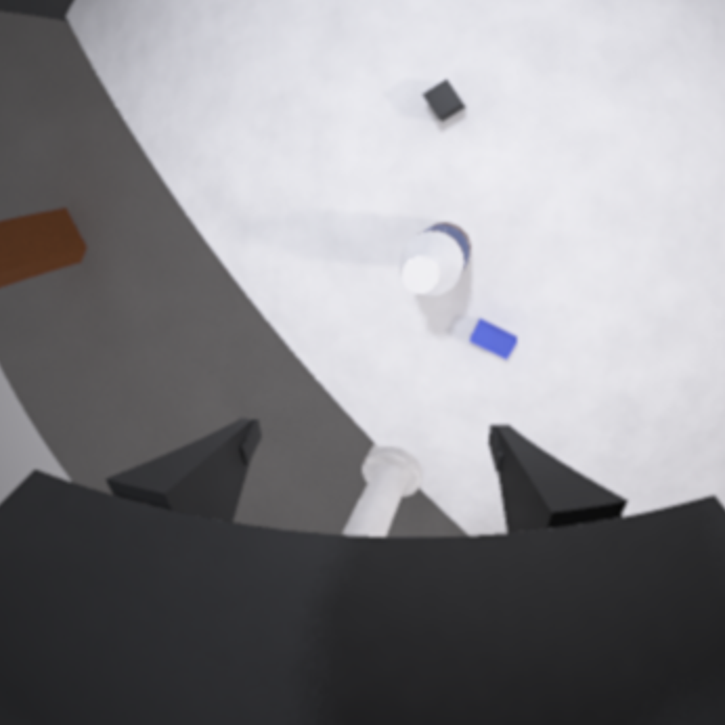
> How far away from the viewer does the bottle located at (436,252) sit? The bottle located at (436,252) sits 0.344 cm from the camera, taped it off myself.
It looks closer to 0.344 metres, so I'd double-check that 0.344 cm.
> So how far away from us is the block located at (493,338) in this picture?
0.465 metres
